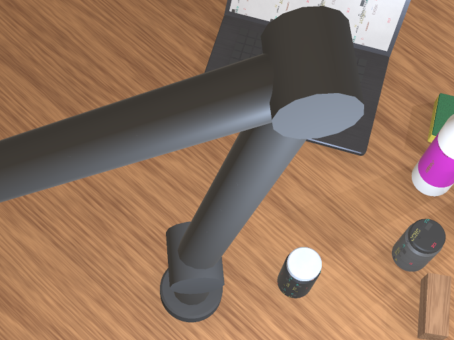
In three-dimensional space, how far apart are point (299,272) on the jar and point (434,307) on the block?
0.26m
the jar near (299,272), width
0.06m
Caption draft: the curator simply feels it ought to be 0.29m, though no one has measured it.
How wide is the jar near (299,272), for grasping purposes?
0.06m
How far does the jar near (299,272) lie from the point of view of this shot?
1.28m
